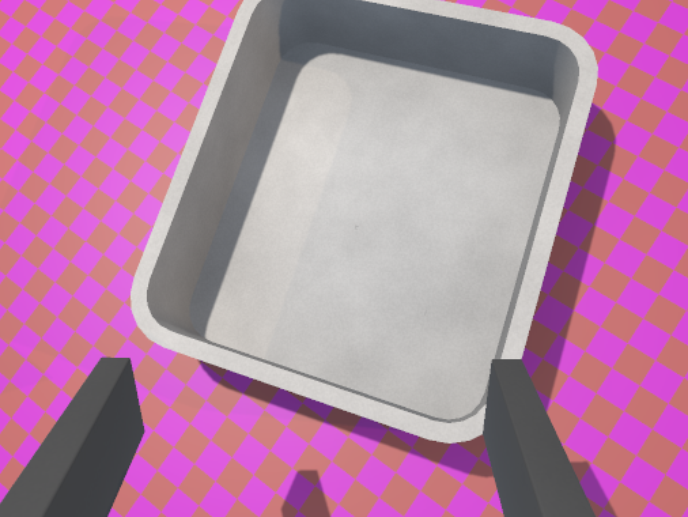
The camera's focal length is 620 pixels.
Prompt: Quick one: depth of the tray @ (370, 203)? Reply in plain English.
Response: The tray @ (370, 203) sits about 22.8 centimetres away.

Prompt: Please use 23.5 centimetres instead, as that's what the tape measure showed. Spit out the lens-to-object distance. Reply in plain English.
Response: Depth: 23.5 centimetres.

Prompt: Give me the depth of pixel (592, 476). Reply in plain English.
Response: The camera is 20.5 centimetres from pixel (592, 476).

